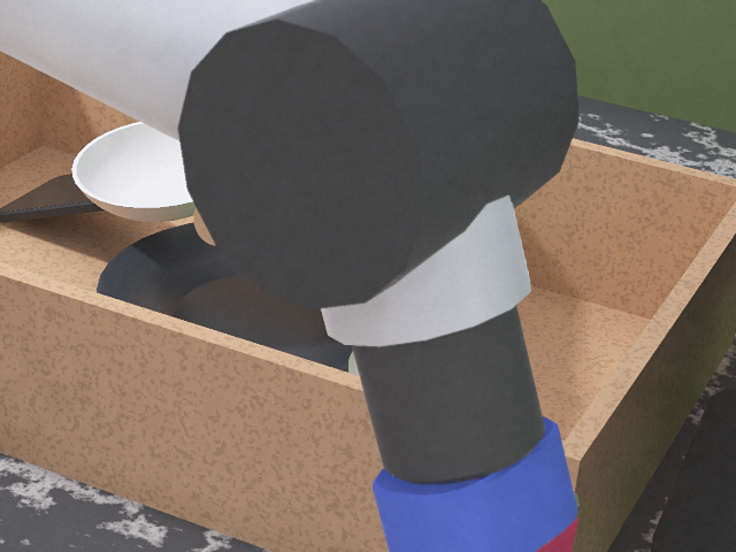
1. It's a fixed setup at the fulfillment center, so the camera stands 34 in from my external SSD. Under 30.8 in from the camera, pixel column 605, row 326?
No
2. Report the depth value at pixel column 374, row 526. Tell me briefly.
Around 35.8 in.
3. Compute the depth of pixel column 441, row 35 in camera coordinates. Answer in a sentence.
The depth is 22.4 in.
